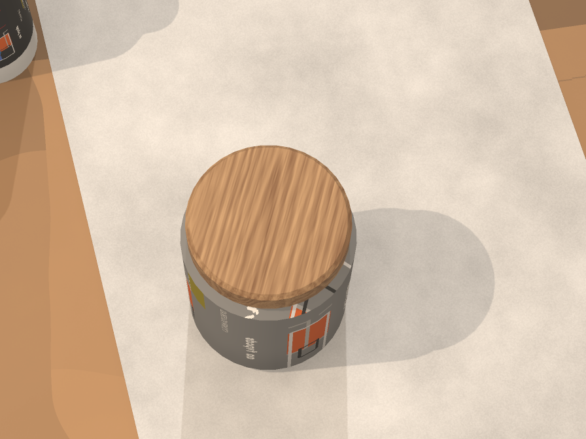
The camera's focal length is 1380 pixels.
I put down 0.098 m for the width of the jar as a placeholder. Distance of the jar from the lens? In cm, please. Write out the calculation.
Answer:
Physical size ≈ 7.4 cm
Edge pixels: (182, 257), (354, 257)
Size in the image = 354 − 182 = 172 px
Depth = focal length × physical size / size in the image = 1380 × 7.4 / 172 = 59.4 cm
